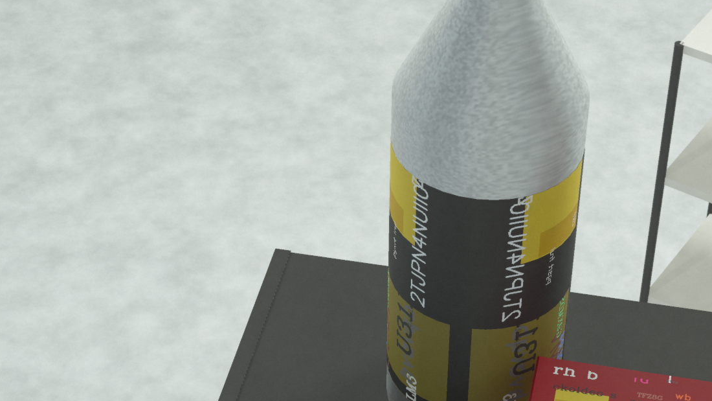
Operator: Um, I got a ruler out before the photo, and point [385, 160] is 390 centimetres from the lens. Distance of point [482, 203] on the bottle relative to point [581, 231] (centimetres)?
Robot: approx. 298.1 centimetres
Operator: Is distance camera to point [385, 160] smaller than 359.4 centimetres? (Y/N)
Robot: N
